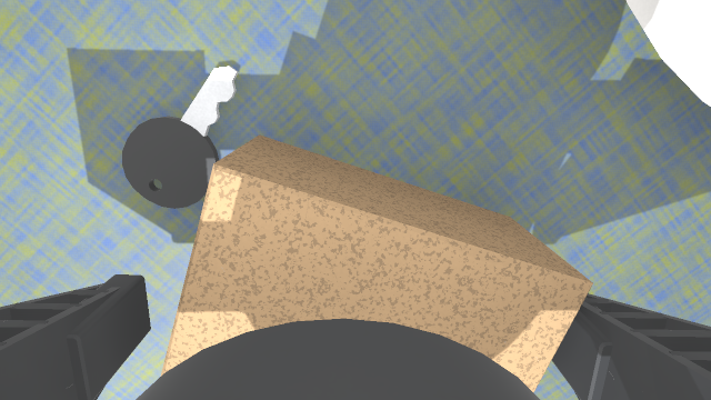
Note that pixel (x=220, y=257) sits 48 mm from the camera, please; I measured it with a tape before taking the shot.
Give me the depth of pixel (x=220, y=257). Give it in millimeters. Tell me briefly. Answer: No need to estimate: it's 48 mm.
